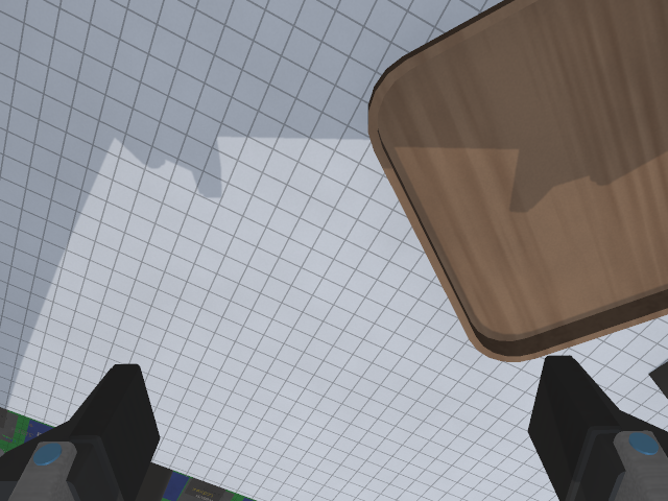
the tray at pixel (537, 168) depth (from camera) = 16 centimetres.
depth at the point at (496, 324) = 19 centimetres.
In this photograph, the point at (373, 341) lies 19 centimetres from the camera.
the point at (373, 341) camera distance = 19 centimetres.
